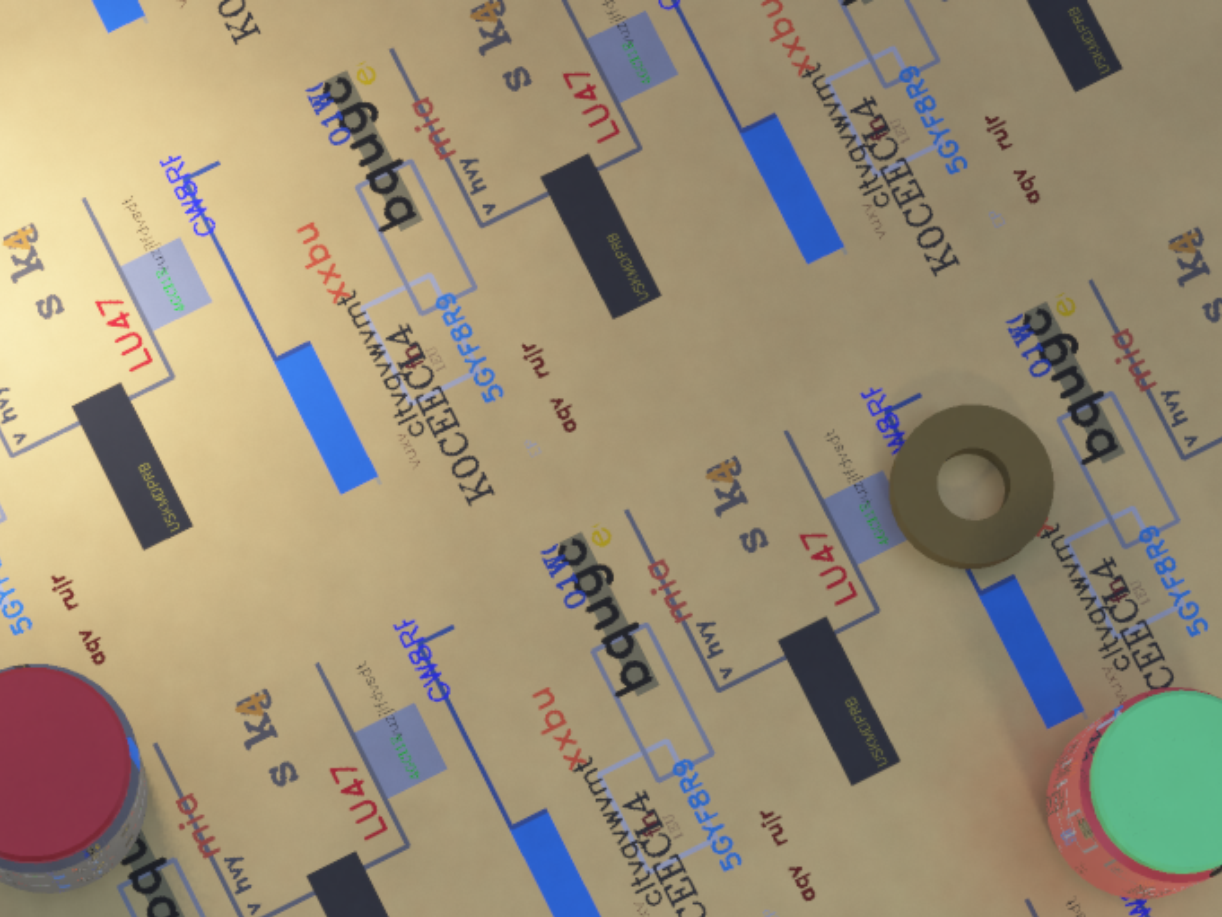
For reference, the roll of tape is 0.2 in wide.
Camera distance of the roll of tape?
roughly 7.7 ft

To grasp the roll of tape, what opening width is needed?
It looks closer to 0.2 ft, so I'd double-check that 0.2 in.

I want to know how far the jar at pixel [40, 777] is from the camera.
roughly 7.2 ft

